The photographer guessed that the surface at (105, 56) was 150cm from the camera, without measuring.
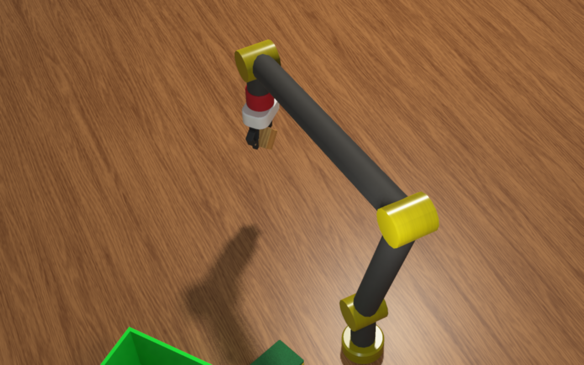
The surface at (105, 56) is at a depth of 243cm.
